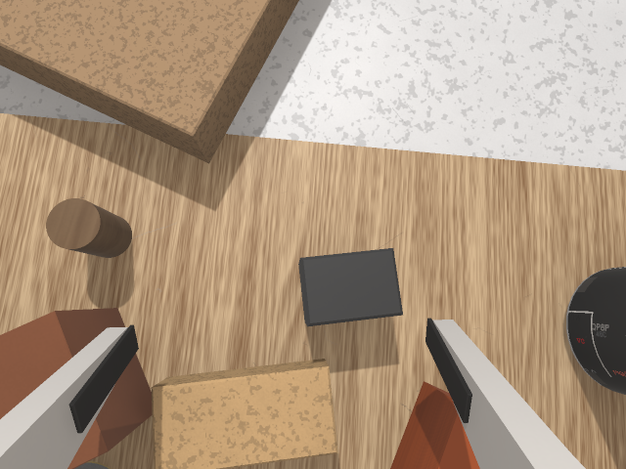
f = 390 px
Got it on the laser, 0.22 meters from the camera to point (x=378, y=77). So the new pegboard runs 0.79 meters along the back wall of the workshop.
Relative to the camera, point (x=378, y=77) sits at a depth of 0.22 meters.
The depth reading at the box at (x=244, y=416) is 0.16 meters.
